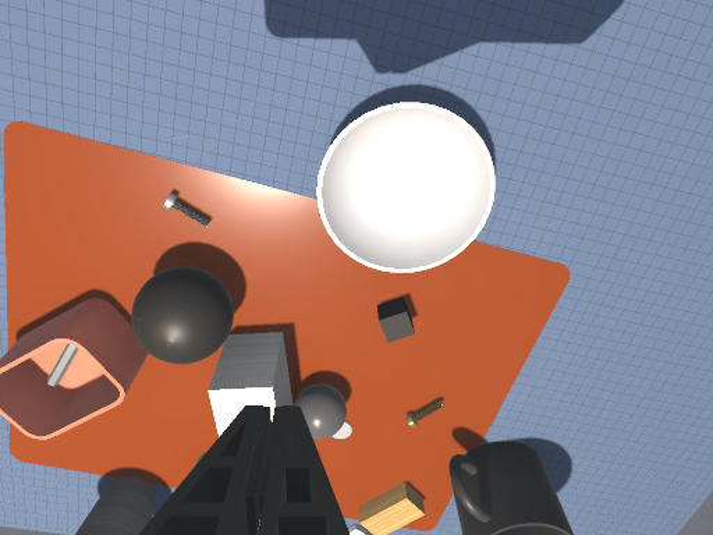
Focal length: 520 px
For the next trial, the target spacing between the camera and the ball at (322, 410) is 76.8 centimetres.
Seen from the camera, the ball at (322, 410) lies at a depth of 39.5 centimetres.
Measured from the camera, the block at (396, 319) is 37.7 centimetres away.
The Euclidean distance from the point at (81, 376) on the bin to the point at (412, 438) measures 28.2 centimetres.
